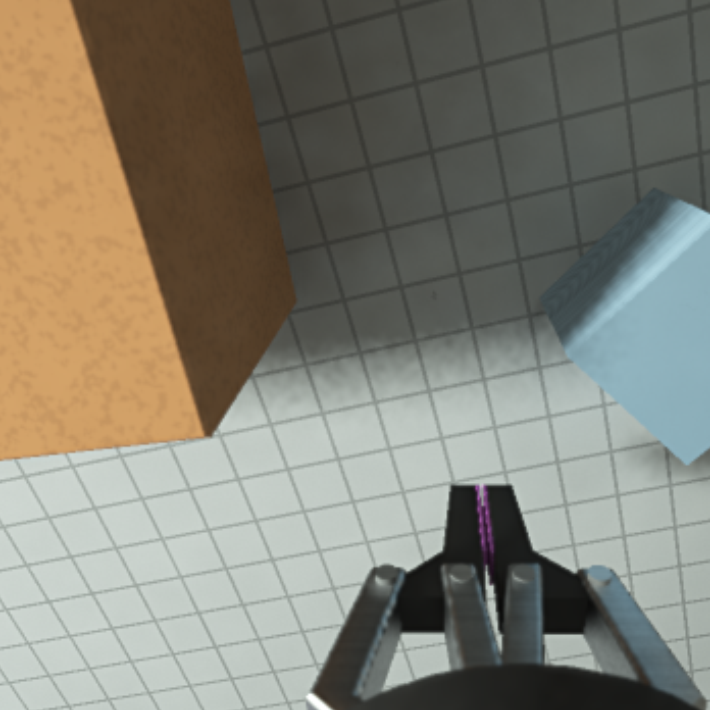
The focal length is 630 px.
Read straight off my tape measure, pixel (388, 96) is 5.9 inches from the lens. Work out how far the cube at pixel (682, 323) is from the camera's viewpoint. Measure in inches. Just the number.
4.8

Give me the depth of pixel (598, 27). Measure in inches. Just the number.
5.4

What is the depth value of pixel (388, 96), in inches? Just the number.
5.9

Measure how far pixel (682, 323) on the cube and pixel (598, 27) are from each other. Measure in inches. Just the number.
2.8

